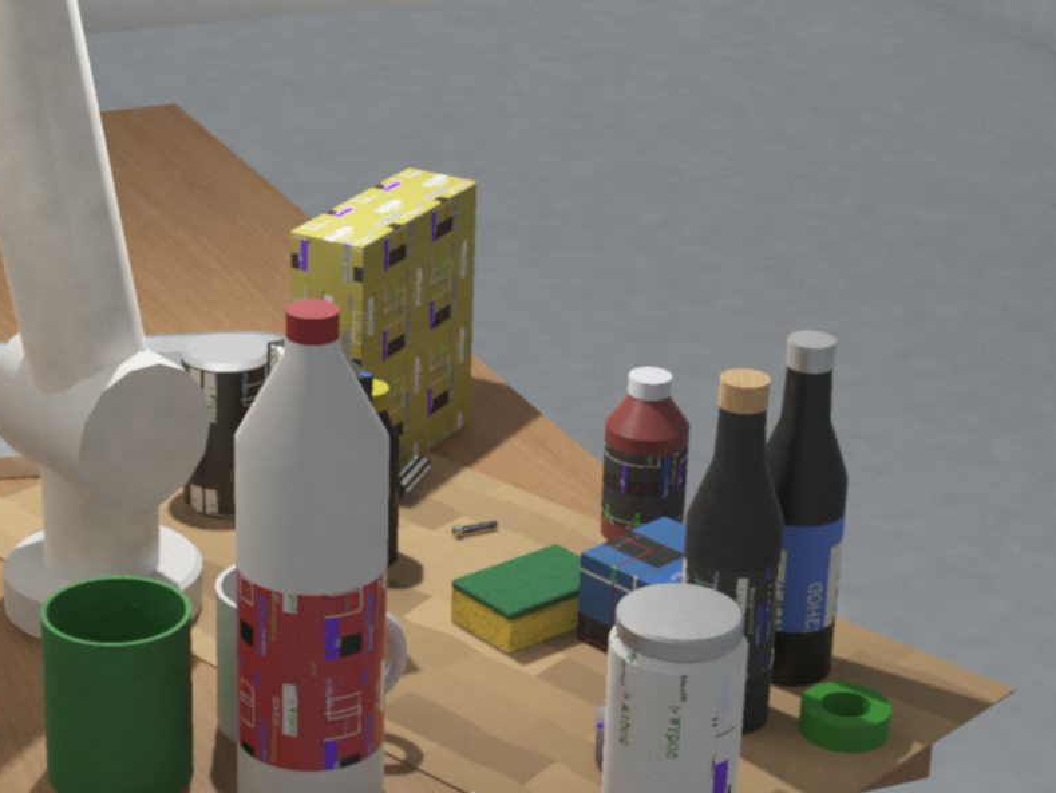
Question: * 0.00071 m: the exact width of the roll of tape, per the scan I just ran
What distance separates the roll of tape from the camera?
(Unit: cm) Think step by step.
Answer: 0.00071 m can't be right, so I'll go by the picture.
Real size ≈ 5.5 cm
Endpoints: (799, 713), (888, 722)
Apparent size = √((888 − 799)² + (722 − 713)²) = 89 px
Focal length ≈ 2720 px
Depth = focal length × real size / apparent size = 2720 × 5.5 / 89 = 168.1 cm
